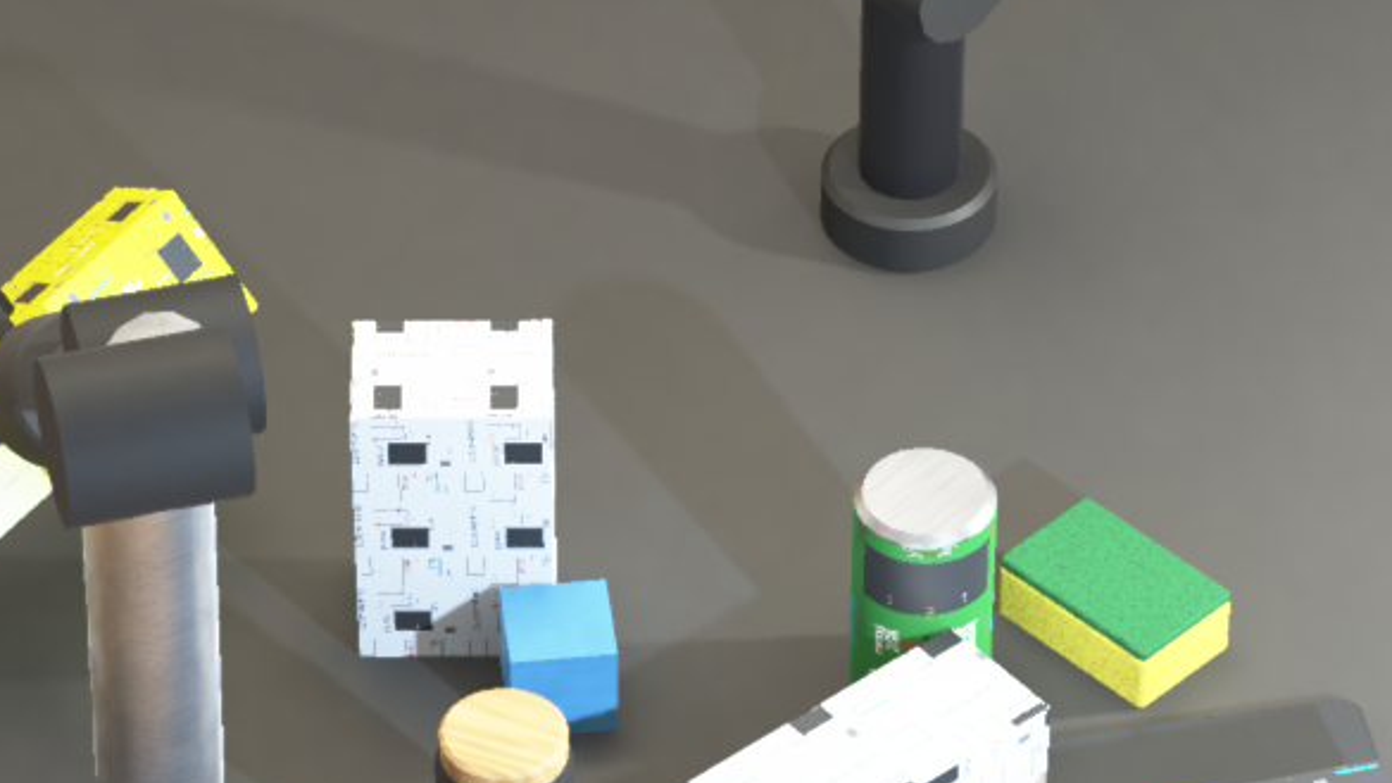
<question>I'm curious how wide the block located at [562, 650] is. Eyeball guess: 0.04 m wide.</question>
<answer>0.05 m</answer>
